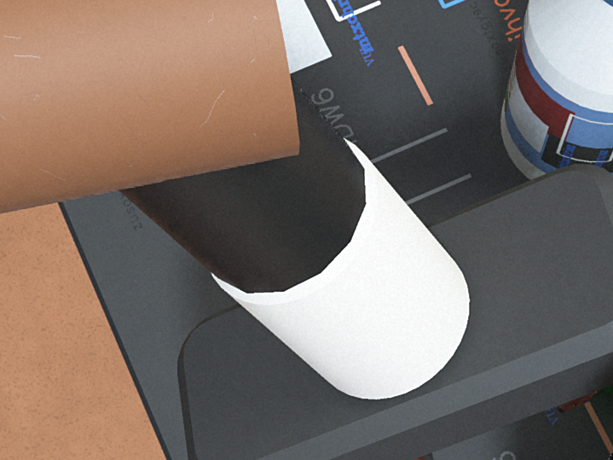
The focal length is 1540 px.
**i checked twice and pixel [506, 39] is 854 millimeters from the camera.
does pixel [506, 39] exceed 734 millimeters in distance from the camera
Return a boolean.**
true

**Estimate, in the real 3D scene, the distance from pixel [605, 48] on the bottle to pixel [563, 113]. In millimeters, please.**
roughly 57 millimeters

